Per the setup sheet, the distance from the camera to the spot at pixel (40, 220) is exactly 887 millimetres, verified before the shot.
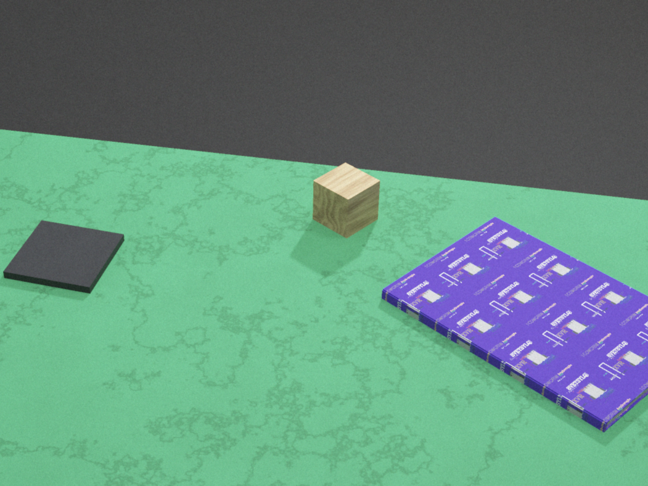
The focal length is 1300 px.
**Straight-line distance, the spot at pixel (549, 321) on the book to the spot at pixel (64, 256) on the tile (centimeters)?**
Straight line: 31.5cm.

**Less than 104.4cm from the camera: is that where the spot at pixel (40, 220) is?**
Yes.

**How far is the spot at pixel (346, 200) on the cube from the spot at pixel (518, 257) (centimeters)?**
11.9cm

